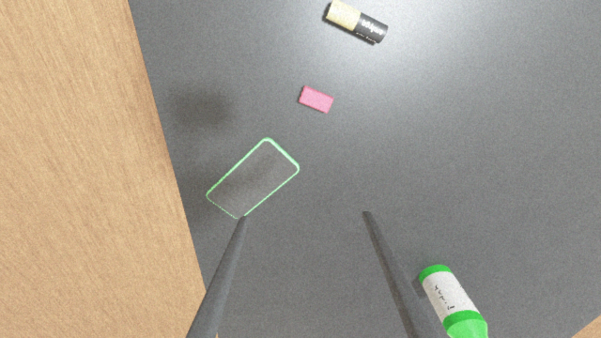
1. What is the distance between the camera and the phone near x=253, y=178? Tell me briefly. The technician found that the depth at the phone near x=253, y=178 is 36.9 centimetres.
36.9 centimetres, as you mentioned.
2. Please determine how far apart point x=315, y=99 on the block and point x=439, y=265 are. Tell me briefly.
46.9 centimetres
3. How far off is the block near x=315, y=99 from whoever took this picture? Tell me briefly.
Depth: 30.1 centimetres.
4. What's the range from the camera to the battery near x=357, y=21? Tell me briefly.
25.3 centimetres from the camera.
